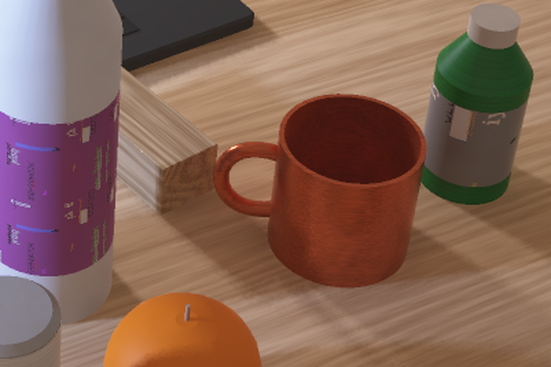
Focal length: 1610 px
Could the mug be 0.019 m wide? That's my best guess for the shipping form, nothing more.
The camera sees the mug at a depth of 0.934 m.
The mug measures 0.121 m across.
